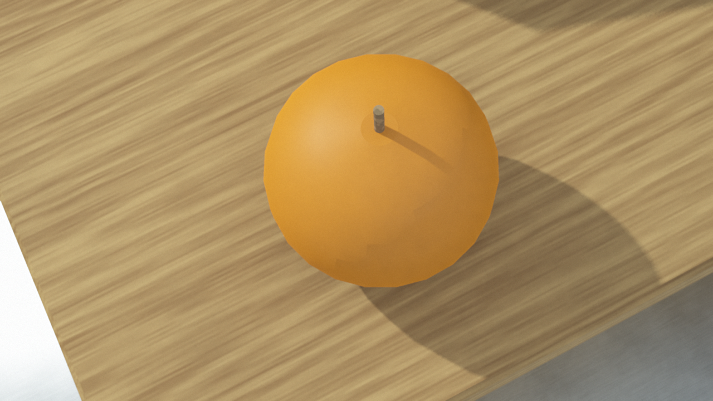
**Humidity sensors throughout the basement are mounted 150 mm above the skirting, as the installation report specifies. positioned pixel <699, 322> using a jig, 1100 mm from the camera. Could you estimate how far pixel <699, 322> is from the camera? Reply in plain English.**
The depth is 1100 mm.

